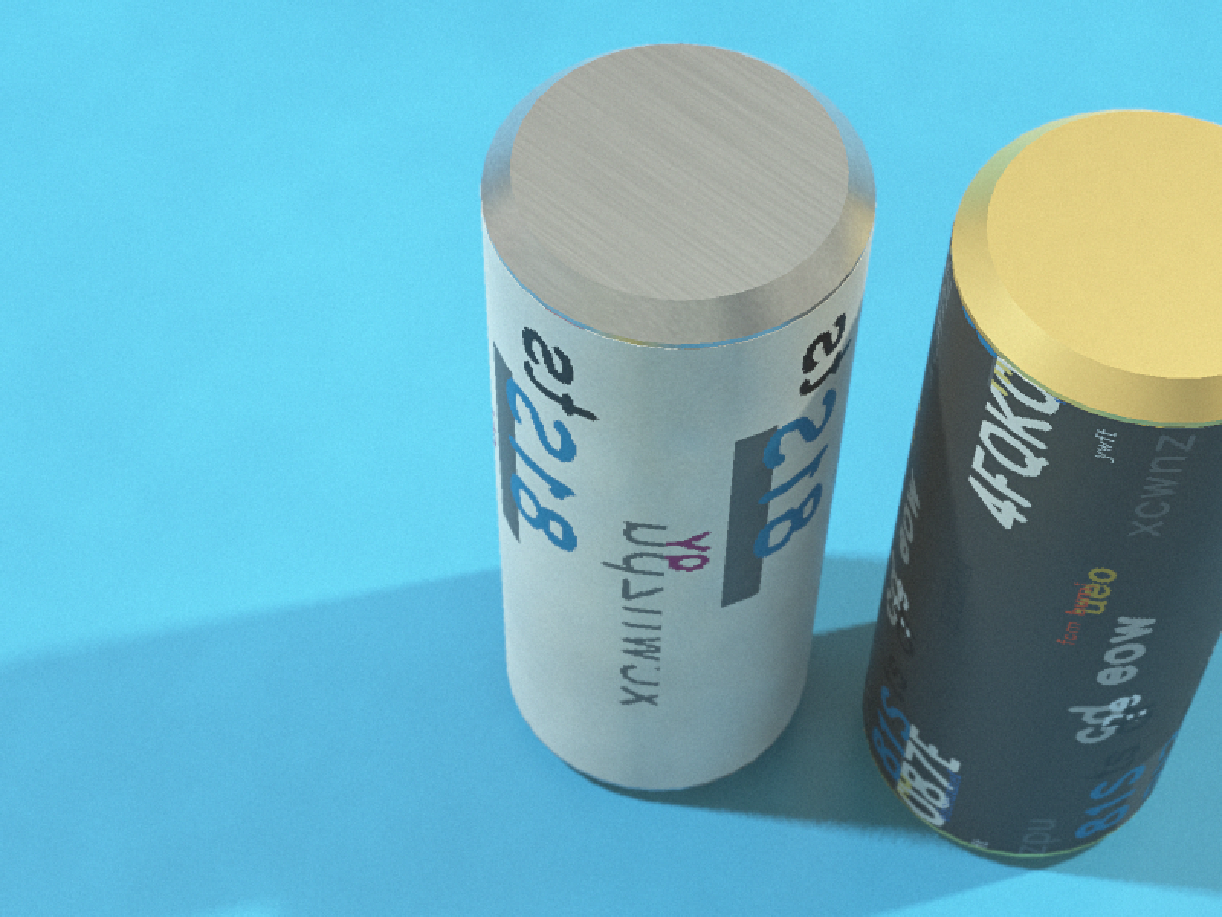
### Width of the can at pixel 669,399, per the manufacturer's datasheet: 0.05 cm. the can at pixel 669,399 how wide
It looks closer to 0.05m, so I'd double-check that 0.05 cm.

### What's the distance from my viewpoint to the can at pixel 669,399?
The depth is 0.317m.

